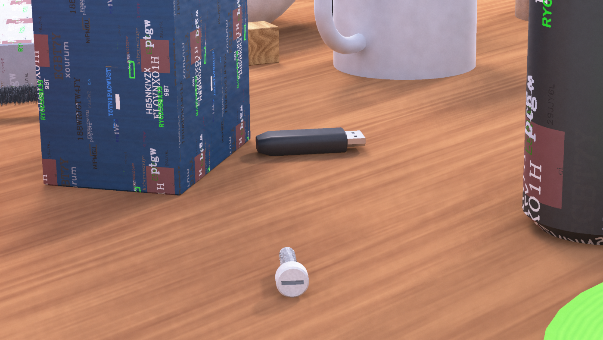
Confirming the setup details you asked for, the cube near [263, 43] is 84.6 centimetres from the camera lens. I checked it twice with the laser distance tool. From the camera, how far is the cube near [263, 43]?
84.6 centimetres

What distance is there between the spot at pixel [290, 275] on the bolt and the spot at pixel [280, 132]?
18.7 centimetres

